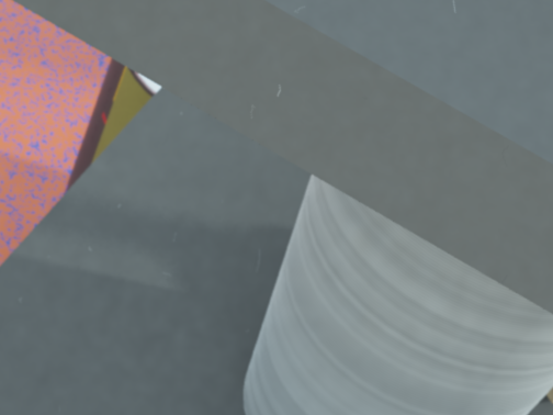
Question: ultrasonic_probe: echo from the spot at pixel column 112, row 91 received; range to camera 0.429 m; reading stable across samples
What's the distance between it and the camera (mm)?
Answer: 429

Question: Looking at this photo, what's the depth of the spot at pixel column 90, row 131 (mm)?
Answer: 444

